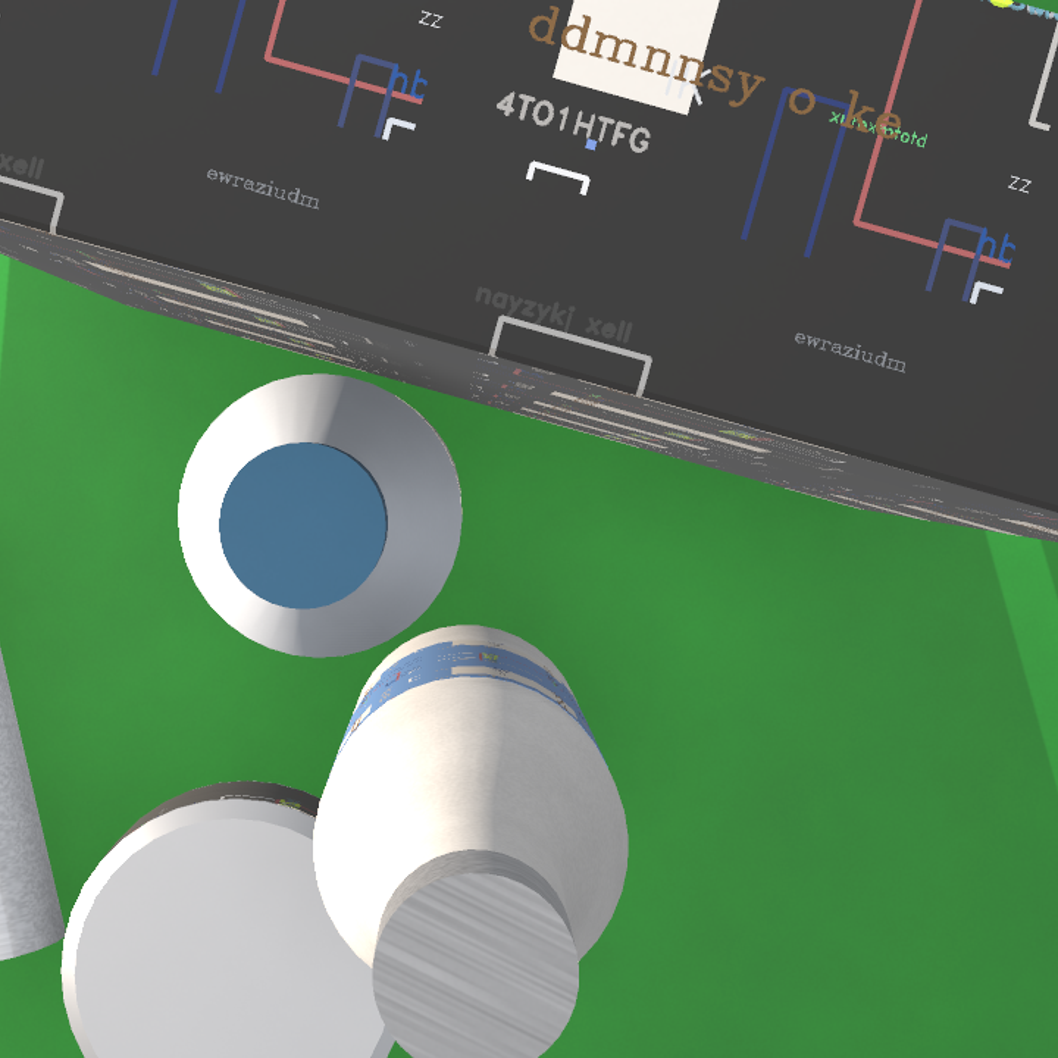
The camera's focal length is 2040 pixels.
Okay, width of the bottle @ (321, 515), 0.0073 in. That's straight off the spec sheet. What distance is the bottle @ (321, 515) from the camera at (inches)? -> 14.4 in.
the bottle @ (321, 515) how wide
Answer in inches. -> Roughly 2.2 in. The 0.0073 in figure must have the wrong number or unit.
